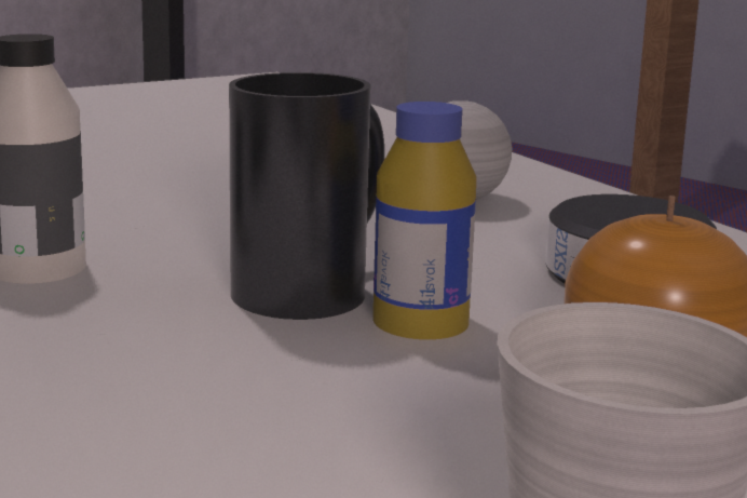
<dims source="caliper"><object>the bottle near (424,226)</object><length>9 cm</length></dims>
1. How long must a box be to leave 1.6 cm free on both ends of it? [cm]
12.2 cm
